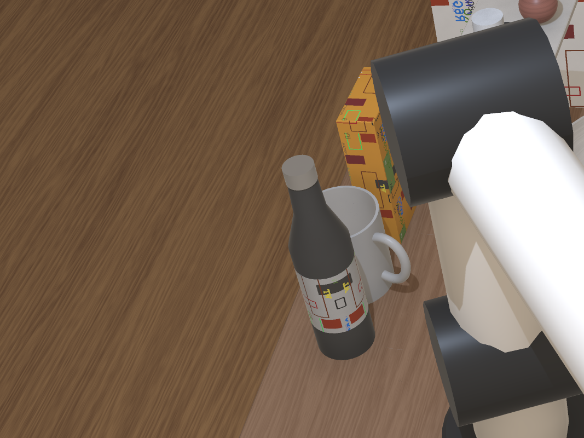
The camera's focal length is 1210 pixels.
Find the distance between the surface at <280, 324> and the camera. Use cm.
225.9
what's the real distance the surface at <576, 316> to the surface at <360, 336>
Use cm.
48.6
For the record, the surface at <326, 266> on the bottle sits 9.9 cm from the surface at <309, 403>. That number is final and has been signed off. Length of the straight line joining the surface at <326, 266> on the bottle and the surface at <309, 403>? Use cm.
9.9
